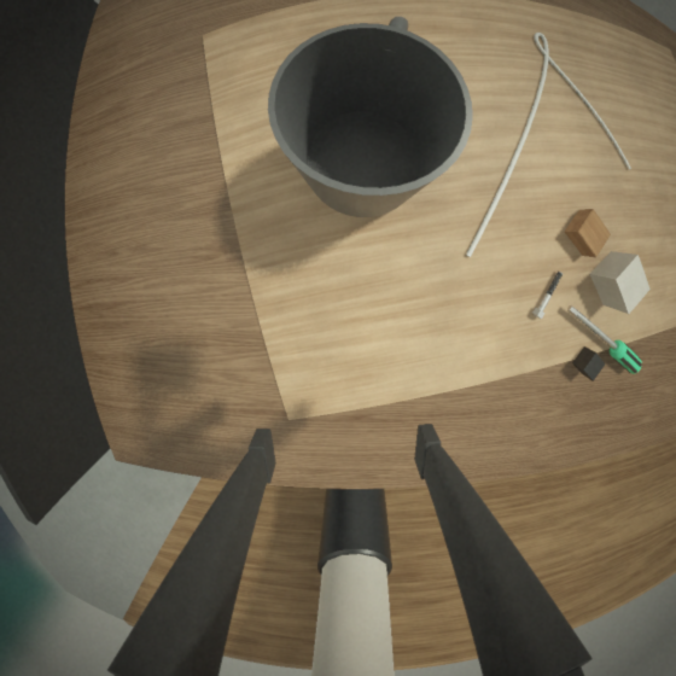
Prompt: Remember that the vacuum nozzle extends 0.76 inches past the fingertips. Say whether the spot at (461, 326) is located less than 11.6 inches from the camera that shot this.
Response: yes

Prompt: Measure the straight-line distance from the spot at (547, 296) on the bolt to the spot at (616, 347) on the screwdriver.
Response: ~4.1 inches

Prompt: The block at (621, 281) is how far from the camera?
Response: ~7.5 inches

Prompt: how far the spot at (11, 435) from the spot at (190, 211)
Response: ~11.3 inches

